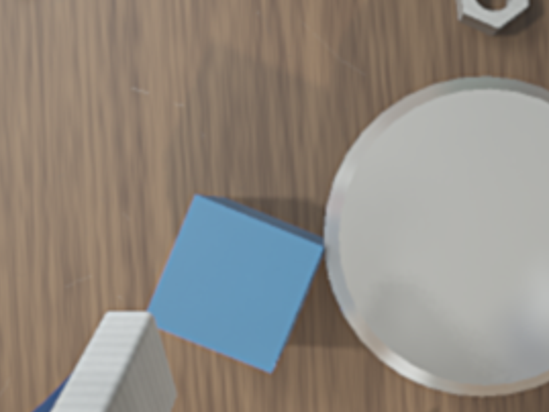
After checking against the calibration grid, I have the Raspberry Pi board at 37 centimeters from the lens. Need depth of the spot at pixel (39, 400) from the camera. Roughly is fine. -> The depth is 22 centimeters.
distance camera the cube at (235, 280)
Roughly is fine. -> 18 centimeters or so.
